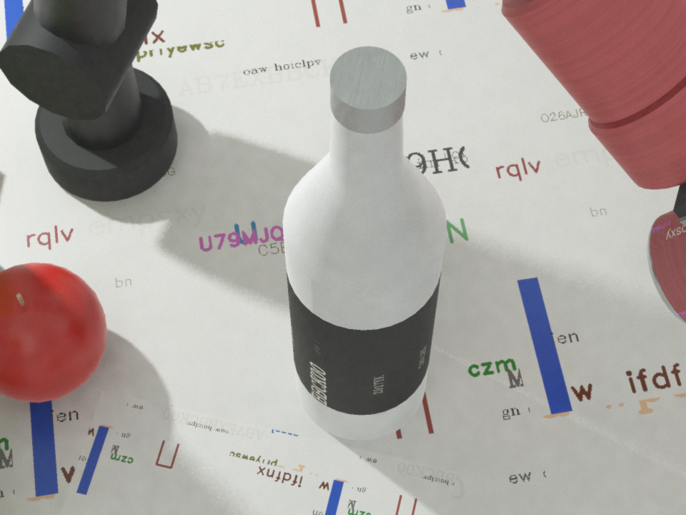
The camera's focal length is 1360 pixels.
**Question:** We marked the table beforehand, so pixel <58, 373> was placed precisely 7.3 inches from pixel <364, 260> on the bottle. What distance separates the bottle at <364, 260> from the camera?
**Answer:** approx. 19.4 inches

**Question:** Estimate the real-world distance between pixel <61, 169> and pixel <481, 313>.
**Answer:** approx. 8.7 inches

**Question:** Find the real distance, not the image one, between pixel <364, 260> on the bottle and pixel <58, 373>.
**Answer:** 7.3 inches

